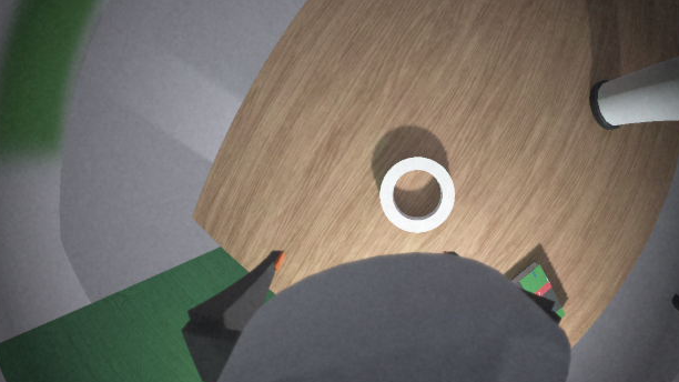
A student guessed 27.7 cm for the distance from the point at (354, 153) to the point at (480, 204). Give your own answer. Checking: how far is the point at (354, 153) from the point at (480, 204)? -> 22.1 cm
